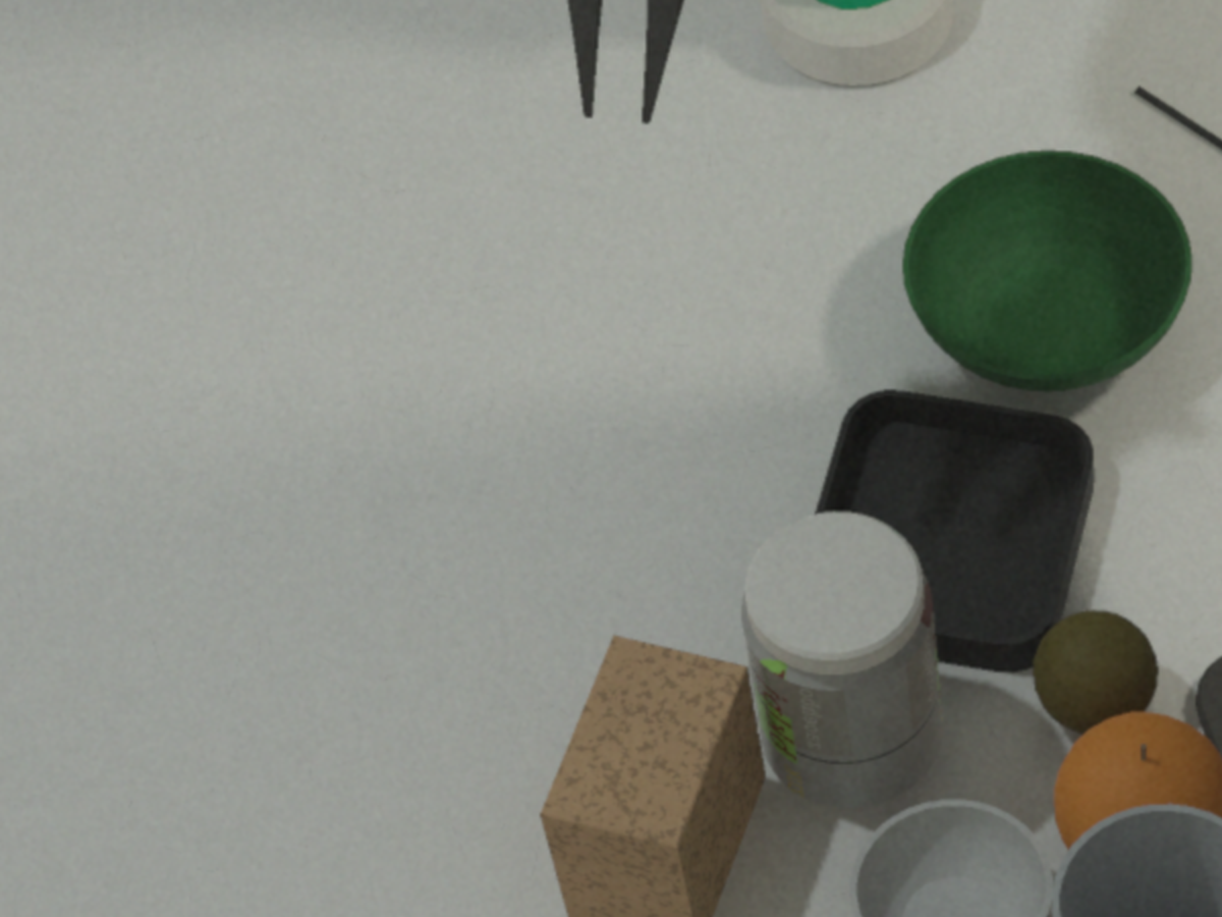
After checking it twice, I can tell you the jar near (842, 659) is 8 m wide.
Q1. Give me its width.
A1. Roughly 8 cm. The 8 m figure must have the wrong number or unit.

